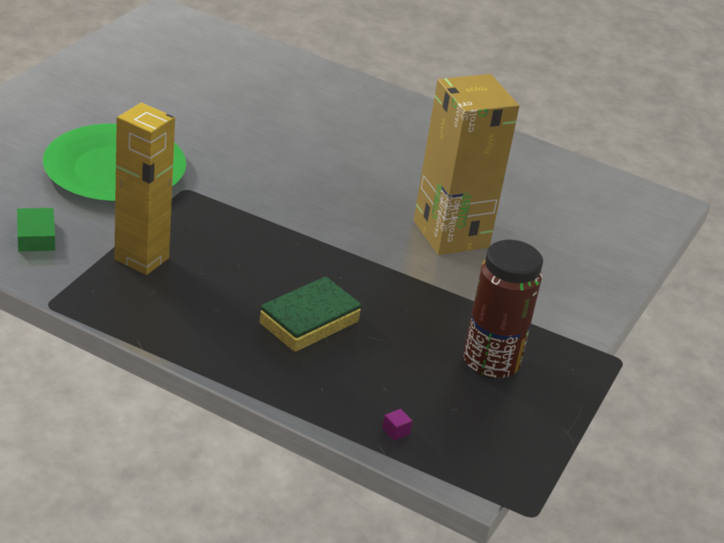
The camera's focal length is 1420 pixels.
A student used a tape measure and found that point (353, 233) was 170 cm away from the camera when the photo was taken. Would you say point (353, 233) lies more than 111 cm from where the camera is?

yes

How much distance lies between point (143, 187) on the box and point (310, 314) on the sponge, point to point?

22 cm

